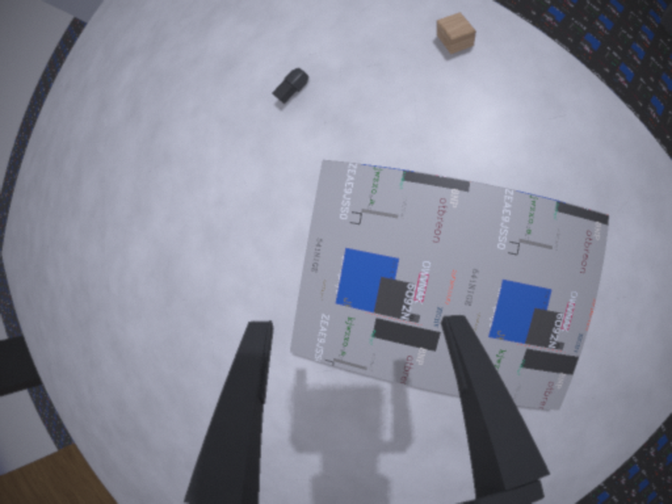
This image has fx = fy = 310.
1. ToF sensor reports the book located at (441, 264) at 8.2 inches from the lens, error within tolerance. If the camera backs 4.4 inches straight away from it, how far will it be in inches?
12.6 inches
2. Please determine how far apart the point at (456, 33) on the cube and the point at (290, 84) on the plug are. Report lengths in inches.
5.7 inches
